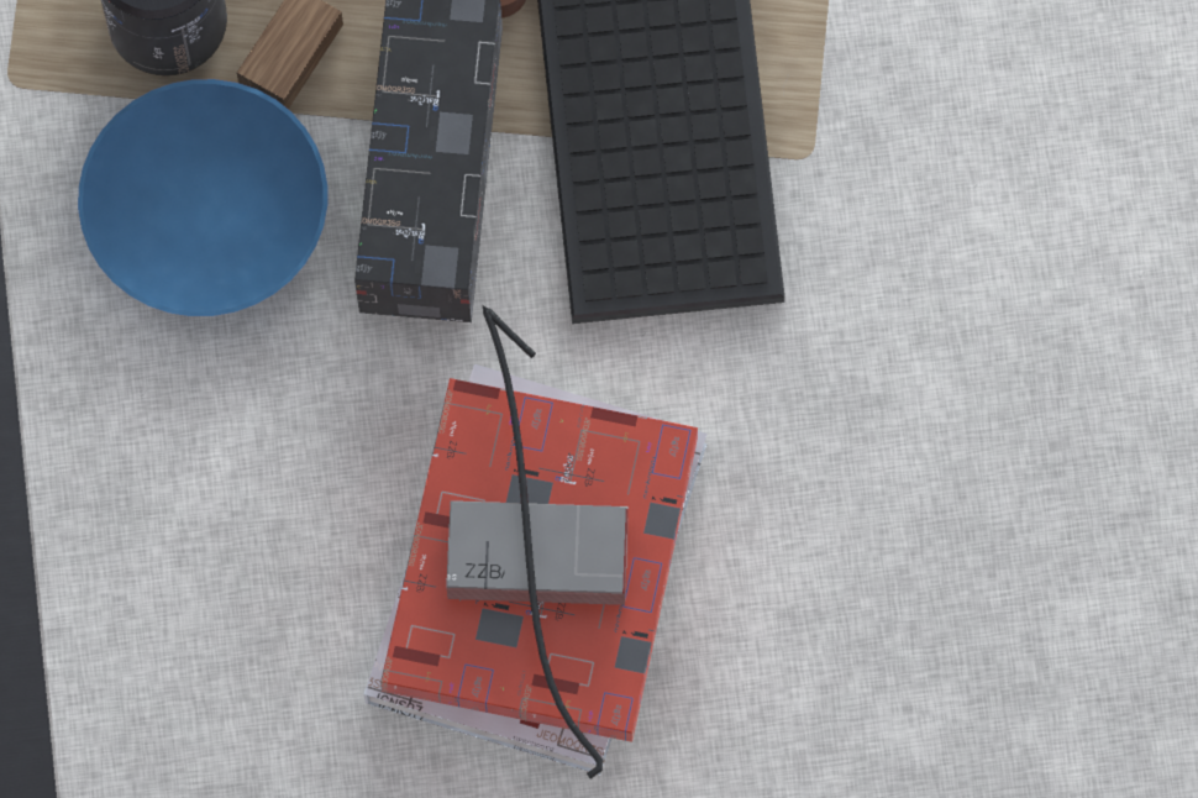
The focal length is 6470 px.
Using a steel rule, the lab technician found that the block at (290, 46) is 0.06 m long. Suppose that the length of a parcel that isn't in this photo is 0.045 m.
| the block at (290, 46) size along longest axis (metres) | 0.06 |
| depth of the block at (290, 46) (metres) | 3.49 |
